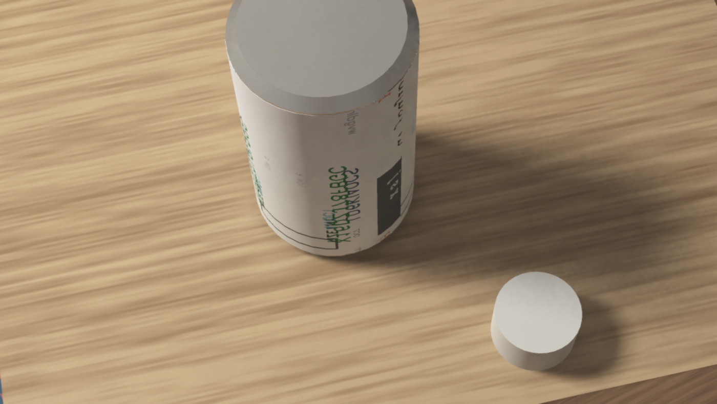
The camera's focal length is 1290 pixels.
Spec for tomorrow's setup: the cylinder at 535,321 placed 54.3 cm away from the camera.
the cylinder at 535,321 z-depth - 49.2 cm.
